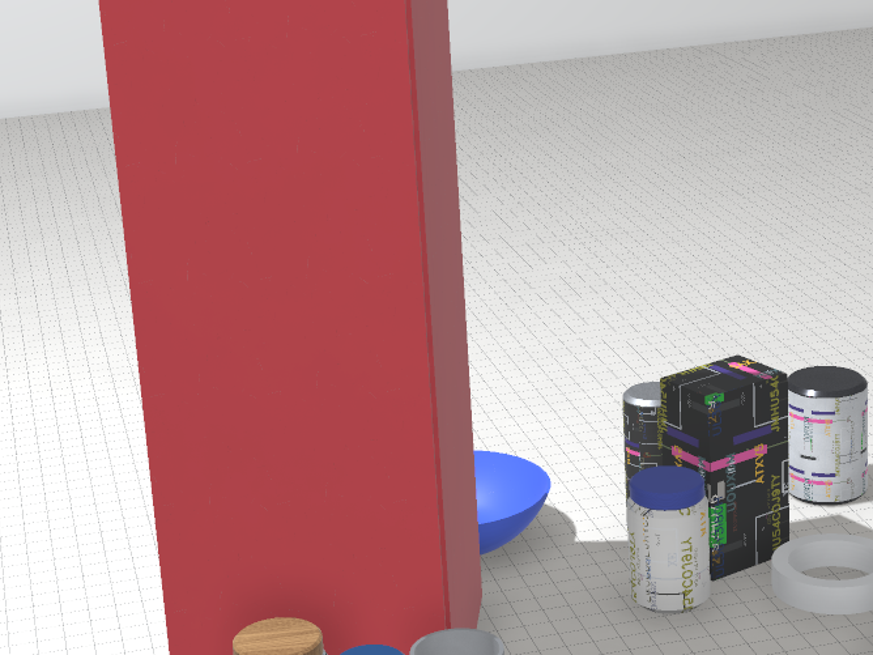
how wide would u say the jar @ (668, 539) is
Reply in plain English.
Edge to edge, the jar @ (668, 539) spans 0.06 meters.

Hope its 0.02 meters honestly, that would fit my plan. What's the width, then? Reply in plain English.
The width of the jar @ (668, 539) is 0.06 meters.

